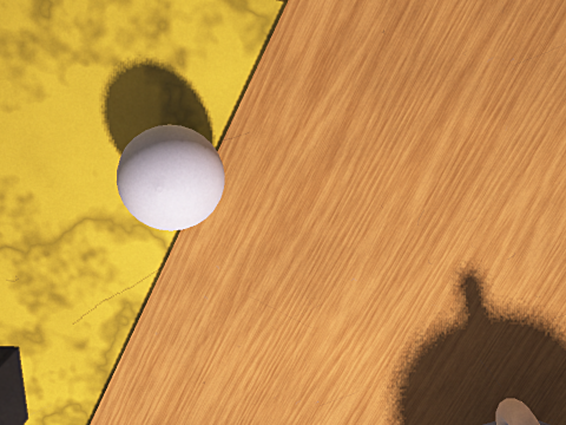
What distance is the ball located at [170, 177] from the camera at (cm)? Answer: 20.5 centimeters
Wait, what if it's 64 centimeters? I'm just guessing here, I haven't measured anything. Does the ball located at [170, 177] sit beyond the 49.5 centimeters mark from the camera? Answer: No
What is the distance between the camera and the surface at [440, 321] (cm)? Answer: 25.7 centimeters
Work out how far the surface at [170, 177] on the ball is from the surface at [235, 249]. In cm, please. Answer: 5.6 centimeters
